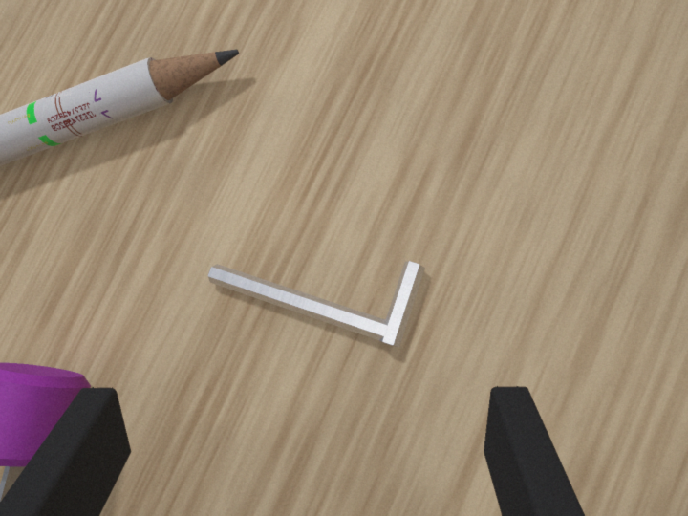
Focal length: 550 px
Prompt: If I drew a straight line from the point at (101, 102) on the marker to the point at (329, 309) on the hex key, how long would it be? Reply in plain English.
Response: About 104 mm.

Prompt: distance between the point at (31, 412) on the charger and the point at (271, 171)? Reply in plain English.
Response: Around 98 mm.

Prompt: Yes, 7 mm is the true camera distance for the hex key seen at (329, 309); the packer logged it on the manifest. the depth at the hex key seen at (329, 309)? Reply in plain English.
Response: That 7 mm doesn't fit this picture. I'd estimate 159 mm.

